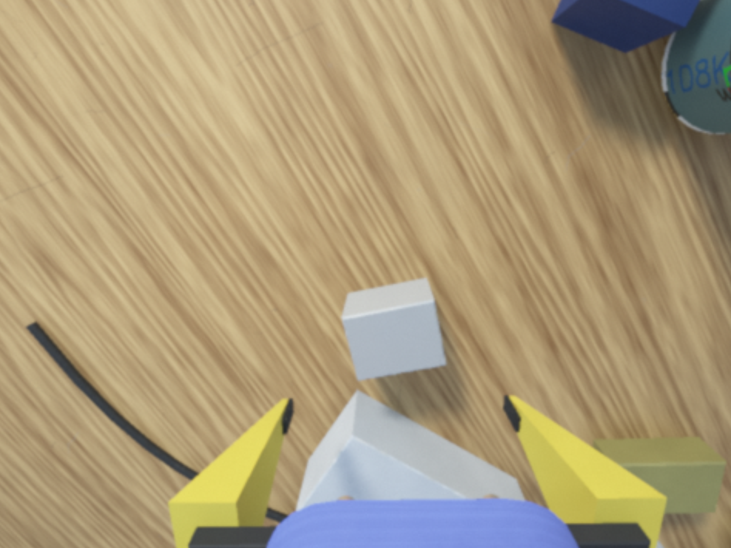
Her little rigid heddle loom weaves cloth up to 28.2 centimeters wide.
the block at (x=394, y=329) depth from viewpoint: 19.4 centimeters
